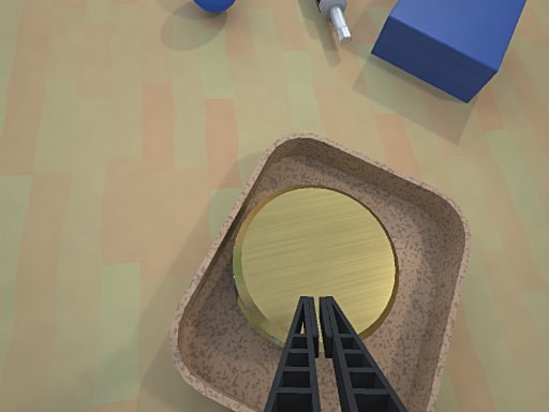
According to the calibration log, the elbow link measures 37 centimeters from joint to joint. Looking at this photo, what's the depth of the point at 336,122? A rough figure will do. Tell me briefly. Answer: About 26 centimeters from the camera.
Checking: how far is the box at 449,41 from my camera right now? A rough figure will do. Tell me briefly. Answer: Depth: 25 centimeters.
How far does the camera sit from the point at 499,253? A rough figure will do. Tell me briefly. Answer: About 23 centimeters from the camera.
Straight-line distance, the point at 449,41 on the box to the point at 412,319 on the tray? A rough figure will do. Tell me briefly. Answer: The distance is about 19 centimeters.
